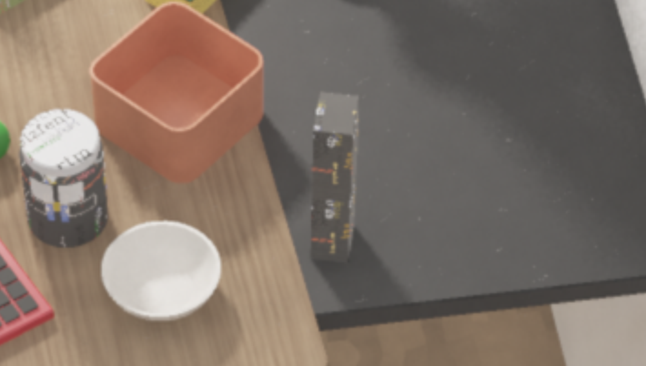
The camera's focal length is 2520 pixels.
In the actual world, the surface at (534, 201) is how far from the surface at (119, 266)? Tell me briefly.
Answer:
roughly 0.4 meters
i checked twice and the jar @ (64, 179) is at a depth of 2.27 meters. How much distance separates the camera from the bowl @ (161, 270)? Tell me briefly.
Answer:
2.33 meters.
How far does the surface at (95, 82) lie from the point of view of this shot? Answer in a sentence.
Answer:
That's 2.38 meters.
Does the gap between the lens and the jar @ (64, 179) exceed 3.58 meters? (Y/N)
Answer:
N
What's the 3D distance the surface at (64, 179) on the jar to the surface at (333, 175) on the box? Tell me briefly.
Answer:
Straight line: 0.24 meters.
